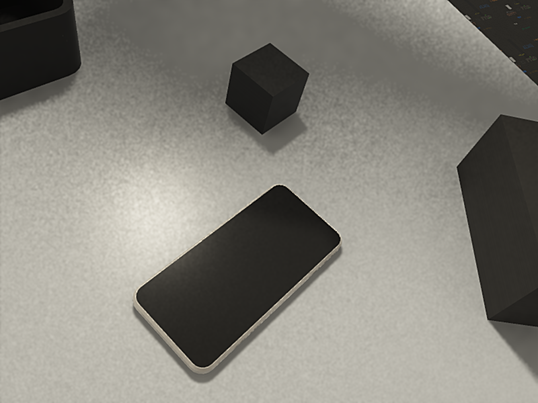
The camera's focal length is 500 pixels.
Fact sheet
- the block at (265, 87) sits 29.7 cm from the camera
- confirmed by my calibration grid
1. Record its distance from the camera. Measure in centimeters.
29.7
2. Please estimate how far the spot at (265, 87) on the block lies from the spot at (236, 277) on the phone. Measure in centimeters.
11.6
